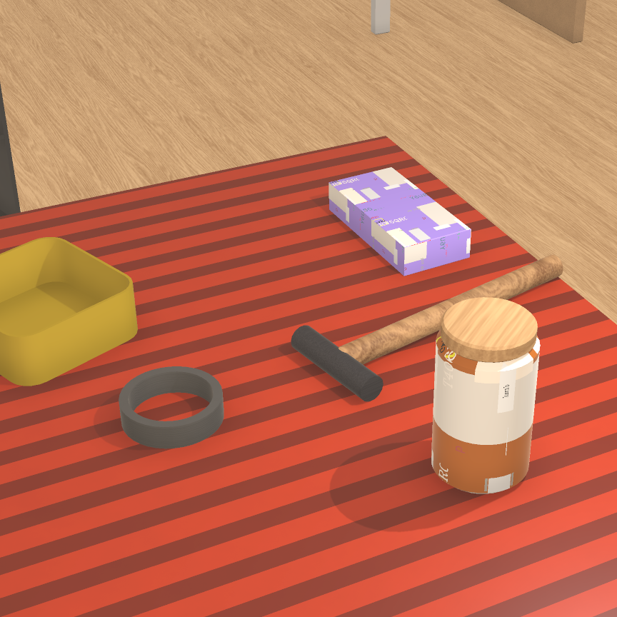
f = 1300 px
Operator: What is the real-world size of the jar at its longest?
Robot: Approximately 16.6 cm.
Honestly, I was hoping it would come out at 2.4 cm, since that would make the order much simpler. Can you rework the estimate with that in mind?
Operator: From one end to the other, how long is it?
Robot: Approximately 16.6 cm.
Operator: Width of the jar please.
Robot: Approximately 8.2 cm.
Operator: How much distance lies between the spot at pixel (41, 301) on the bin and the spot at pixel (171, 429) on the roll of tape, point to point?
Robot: Approximately 29.2 cm.
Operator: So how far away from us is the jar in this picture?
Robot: Approximately 104.1 cm.
